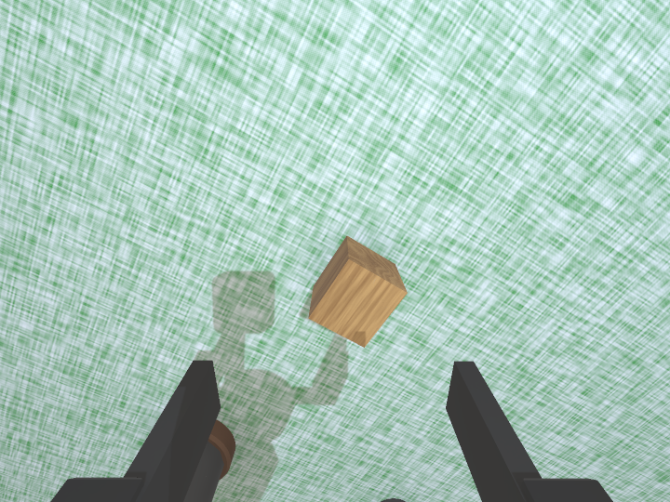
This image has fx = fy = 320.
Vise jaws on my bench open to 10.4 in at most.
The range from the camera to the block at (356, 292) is 8.7 in.
